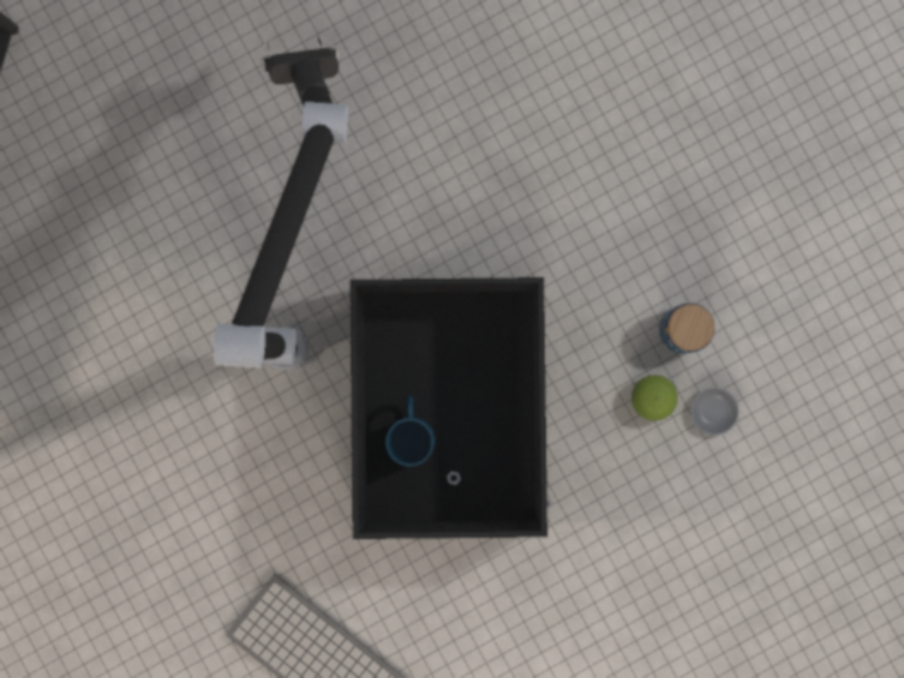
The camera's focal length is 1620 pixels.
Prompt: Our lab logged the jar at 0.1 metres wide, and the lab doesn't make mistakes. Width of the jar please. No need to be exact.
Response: 0.1 metres

